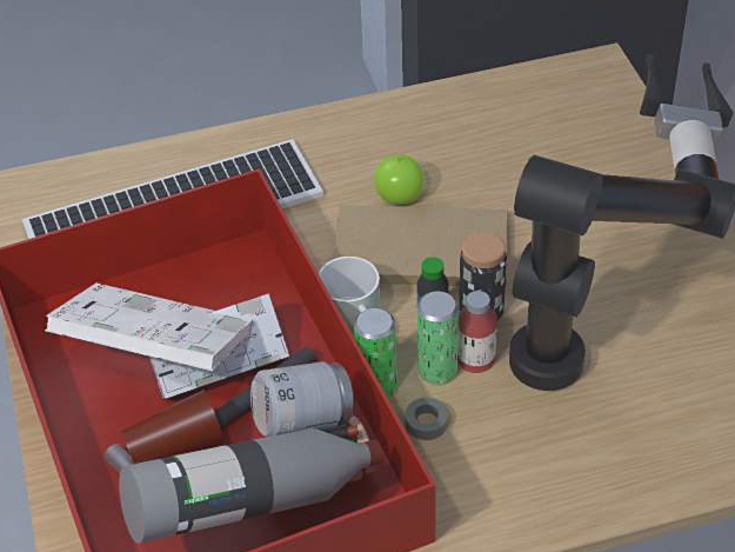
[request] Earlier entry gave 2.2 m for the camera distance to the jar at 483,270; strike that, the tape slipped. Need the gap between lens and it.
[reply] Somewhere near 1.96 m.
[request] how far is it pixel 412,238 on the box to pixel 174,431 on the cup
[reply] roughly 0.5 m
